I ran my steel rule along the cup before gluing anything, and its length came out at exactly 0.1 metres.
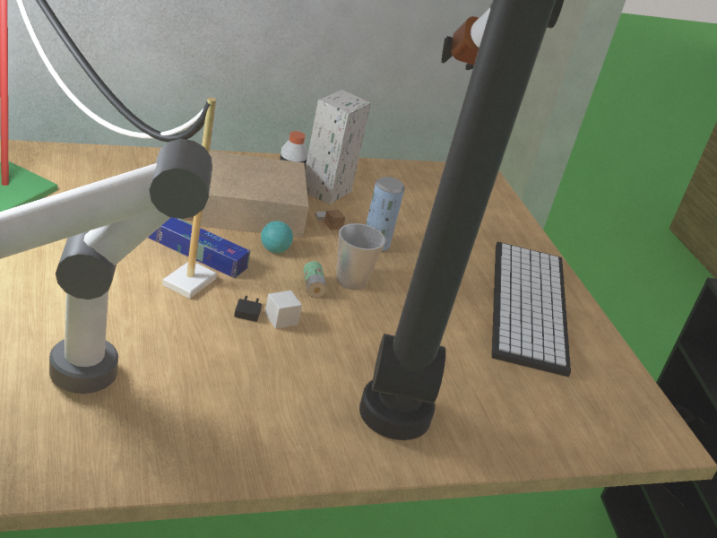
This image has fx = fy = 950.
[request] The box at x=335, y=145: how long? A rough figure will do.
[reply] 0.2 metres
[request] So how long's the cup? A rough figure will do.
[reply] 0.1 metres
